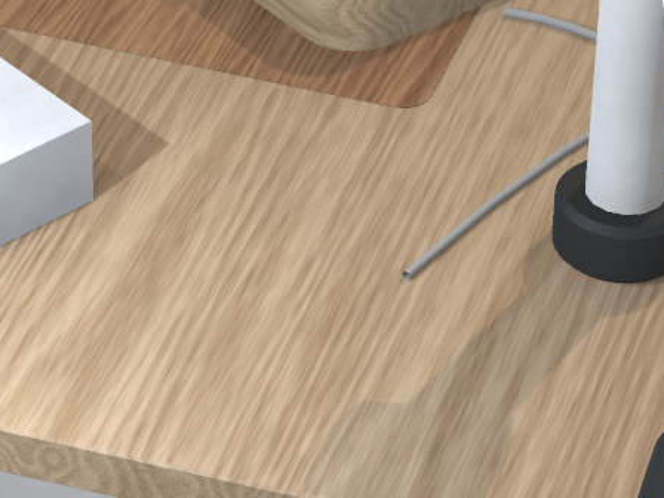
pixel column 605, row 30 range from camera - 1.81 m
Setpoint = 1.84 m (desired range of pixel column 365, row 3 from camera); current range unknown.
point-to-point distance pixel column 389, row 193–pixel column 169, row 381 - 0.19 m
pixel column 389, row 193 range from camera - 1.94 m
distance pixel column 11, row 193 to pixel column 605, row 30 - 0.31 m
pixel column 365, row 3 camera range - 2.02 m
